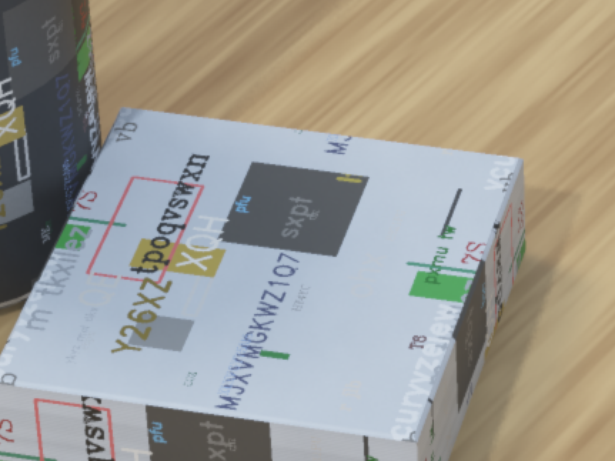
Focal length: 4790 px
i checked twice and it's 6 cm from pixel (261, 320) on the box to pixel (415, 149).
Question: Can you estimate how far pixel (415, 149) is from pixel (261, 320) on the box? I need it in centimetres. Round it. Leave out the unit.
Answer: 6

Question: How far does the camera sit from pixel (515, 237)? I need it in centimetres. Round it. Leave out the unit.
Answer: 95

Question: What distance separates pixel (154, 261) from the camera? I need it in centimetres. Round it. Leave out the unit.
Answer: 93

